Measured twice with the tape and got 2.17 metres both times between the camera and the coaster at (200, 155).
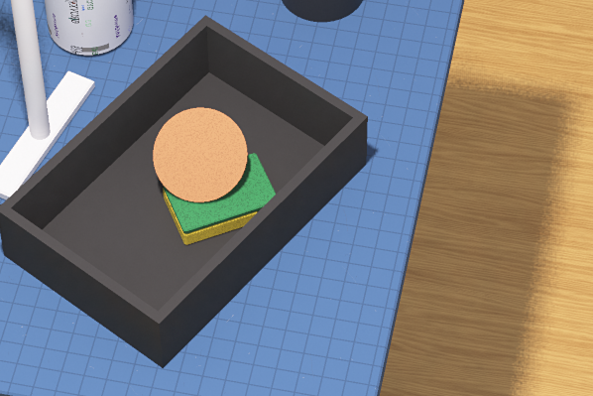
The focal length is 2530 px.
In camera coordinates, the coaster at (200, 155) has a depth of 2.17 metres.
